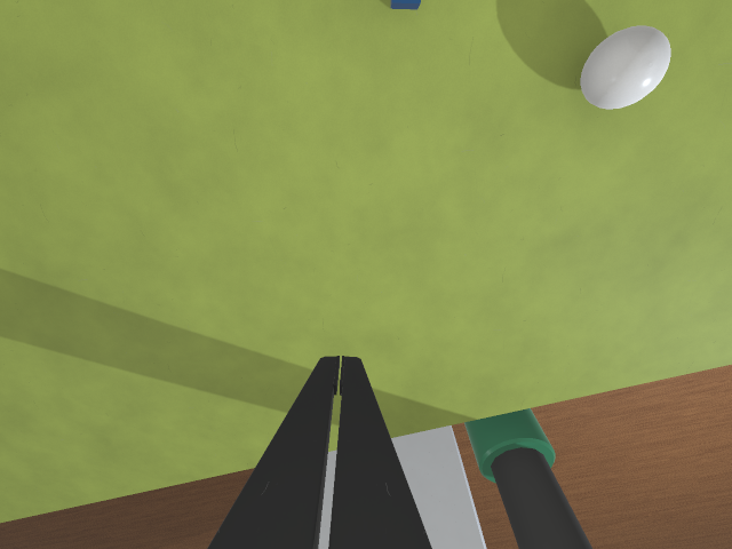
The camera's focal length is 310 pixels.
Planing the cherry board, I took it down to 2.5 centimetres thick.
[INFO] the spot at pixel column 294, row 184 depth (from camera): 24.5 centimetres
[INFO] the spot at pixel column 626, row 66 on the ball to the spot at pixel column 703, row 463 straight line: 272 centimetres
